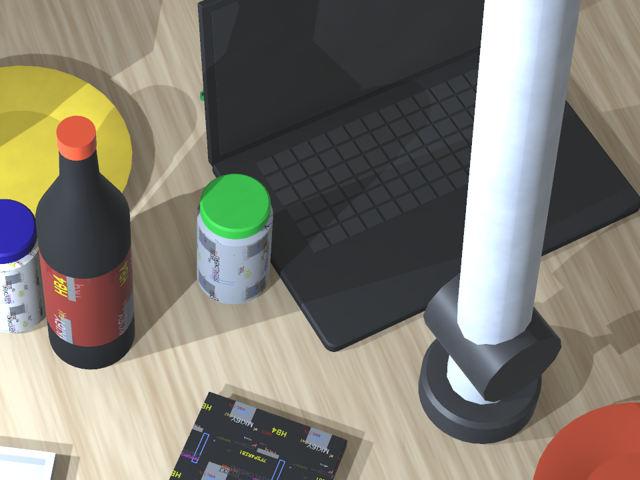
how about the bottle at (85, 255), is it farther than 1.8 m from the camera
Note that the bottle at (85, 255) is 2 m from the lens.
yes
